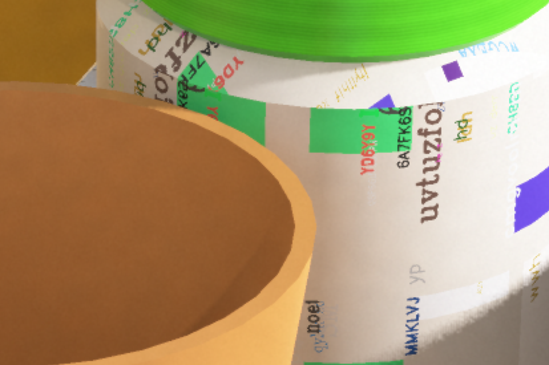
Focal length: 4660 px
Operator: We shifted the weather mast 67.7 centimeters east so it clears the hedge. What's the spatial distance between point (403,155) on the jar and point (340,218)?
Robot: Taking depth into account, point (403,155) on the jar and point (340,218) are 1.3 centimeters apart.
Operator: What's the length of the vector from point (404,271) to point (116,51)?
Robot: A straight line from point (404,271) to point (116,51) would be 5.4 centimeters long.
